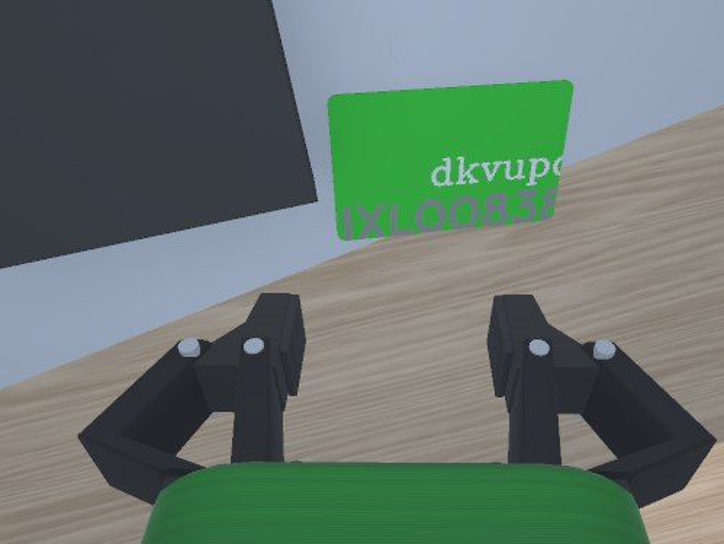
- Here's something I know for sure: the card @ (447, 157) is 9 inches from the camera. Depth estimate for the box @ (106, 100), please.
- around 7 inches
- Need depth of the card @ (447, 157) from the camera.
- 9 inches
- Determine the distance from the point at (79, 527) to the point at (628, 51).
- around 14 inches
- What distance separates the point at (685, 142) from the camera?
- around 10 inches
